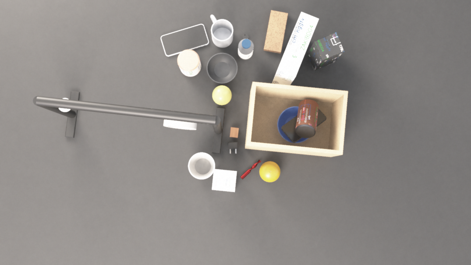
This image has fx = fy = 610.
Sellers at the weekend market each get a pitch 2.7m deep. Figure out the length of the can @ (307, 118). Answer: 0.13m
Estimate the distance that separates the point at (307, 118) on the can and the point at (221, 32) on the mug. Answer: 0.45m
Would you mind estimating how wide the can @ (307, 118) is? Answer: 0.07m
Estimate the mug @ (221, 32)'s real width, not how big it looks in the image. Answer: 0.08m
